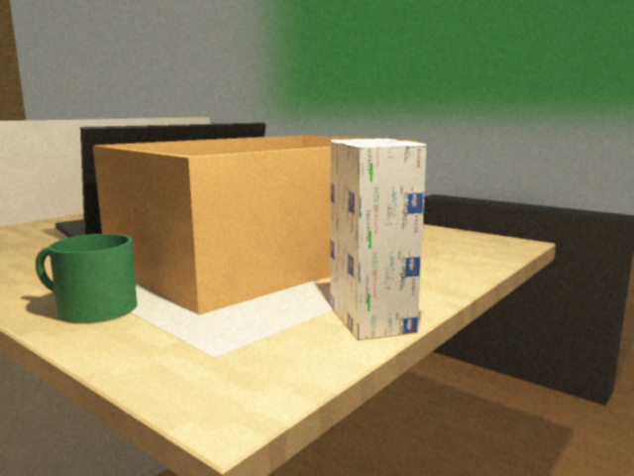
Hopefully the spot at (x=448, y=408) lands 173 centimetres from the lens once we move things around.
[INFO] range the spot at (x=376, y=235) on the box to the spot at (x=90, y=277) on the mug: 30 centimetres
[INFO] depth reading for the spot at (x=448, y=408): 170 centimetres
